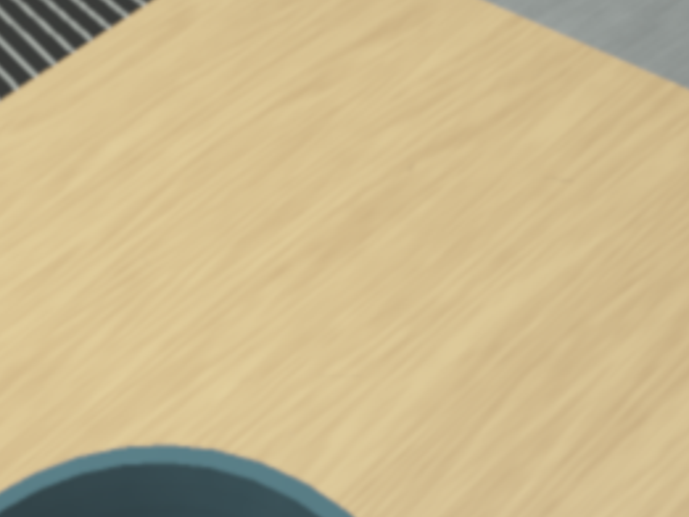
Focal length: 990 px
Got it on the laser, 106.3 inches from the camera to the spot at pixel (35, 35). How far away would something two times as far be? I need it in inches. Going by the figure you gave, it's 212.6 inches.
